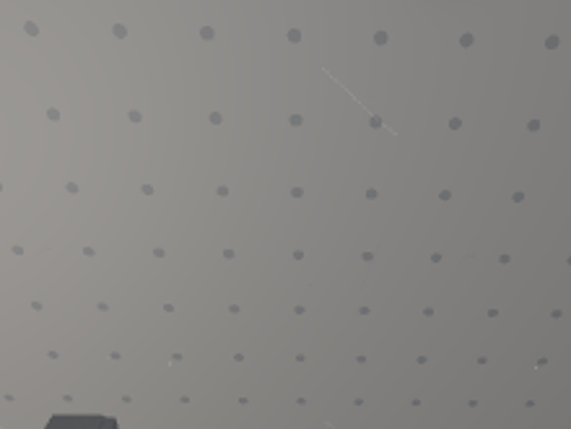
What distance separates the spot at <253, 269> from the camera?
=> about 536 millimeters
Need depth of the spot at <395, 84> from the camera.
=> about 455 millimeters
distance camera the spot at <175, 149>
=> about 490 millimeters
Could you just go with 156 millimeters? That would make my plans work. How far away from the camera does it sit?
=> about 490 millimeters
